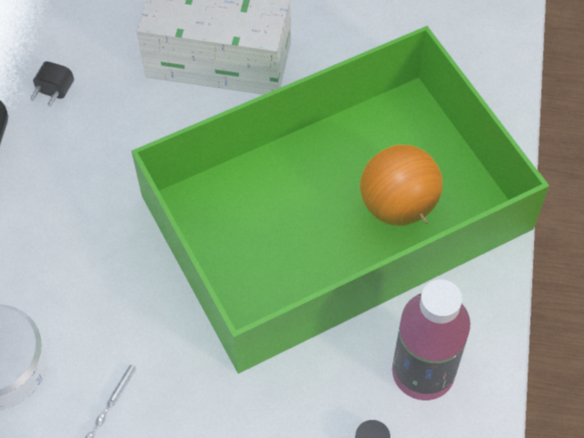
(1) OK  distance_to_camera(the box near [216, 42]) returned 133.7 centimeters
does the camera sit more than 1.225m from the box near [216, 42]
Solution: Yes.
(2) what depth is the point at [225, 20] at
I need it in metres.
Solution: 1.353m.
